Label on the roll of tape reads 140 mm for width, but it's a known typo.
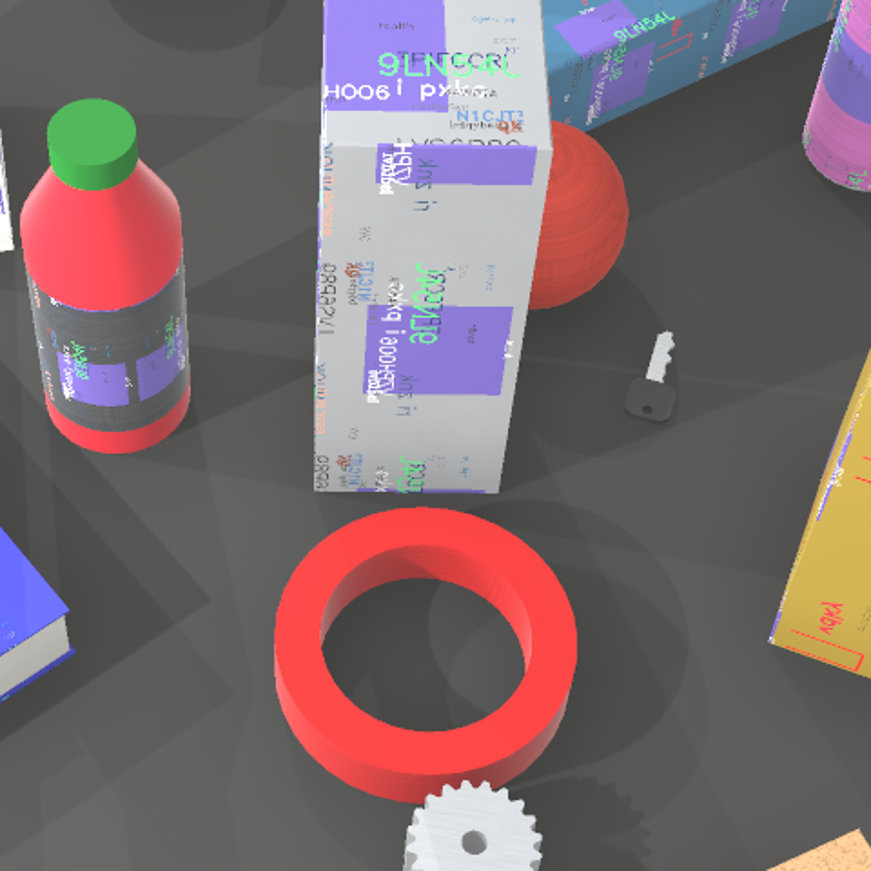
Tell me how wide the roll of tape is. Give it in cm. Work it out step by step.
Distance ≈ 77.6 cm
Opposite edges: (274, 655), (576, 655)
Apparent span = 576 - 274 = 302 px
Focal length ≈ 2180 px
Actual span = distance × apparent span / focal length = 77.6 × 302 / 2180 = 10.8 cm
